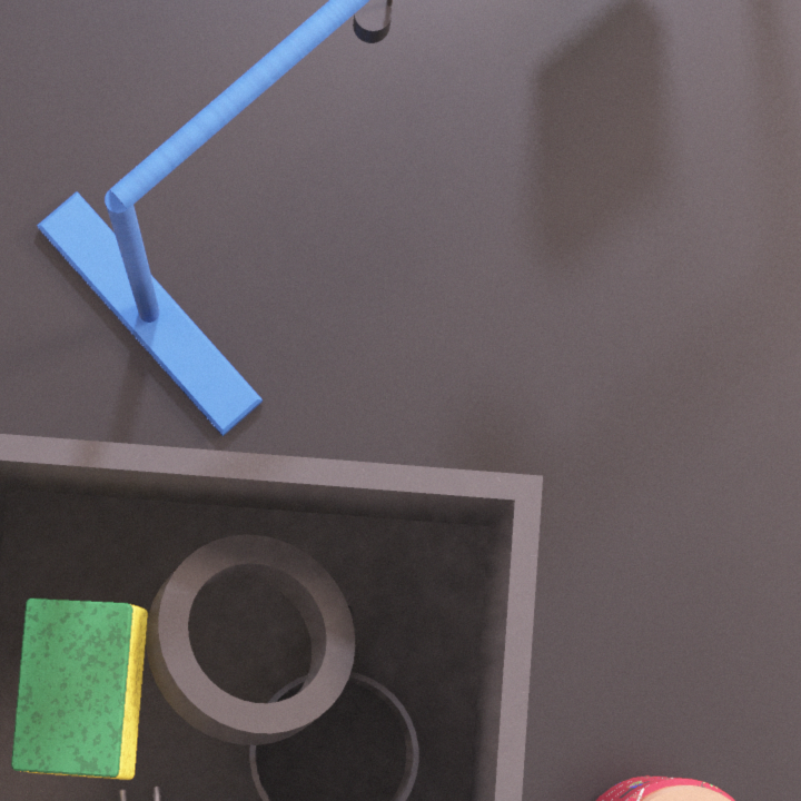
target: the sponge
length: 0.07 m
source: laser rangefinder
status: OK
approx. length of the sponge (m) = 0.07
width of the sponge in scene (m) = 0.05
